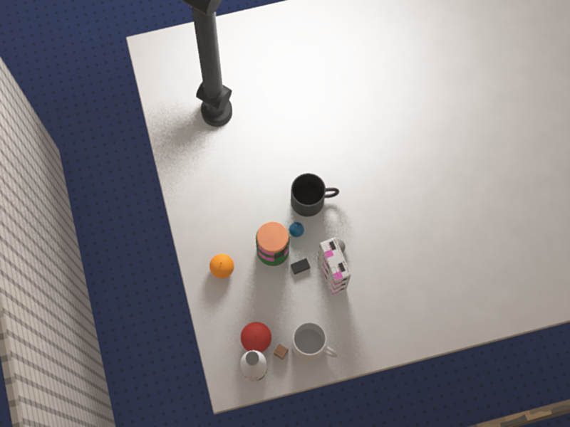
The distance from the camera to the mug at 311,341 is 2.4 m.
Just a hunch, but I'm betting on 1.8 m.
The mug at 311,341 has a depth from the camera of 2.4 m.
